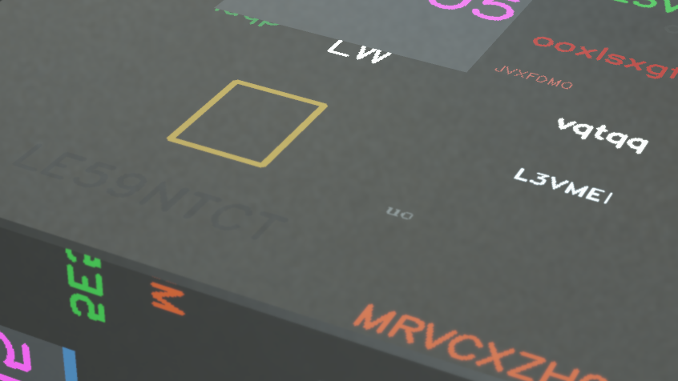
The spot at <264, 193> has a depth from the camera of 0.207 metres.
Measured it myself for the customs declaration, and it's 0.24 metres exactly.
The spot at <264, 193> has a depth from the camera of 0.24 metres.
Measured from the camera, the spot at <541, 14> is 0.29 metres away.
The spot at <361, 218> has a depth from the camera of 0.235 metres.
